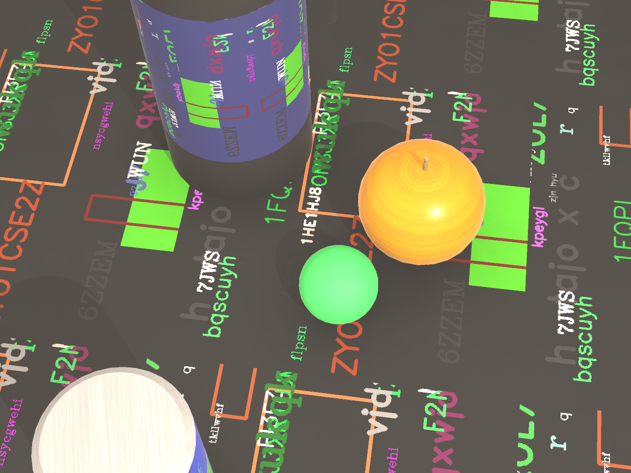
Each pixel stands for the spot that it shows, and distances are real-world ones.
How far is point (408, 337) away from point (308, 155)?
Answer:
133 millimetres.
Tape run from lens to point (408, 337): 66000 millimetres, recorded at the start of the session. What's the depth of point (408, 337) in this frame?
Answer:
66000 millimetres can't be right. It looks like about 563 millimetres.
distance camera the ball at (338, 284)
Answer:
535 millimetres.
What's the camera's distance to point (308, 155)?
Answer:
624 millimetres.
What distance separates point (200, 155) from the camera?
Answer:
577 millimetres.
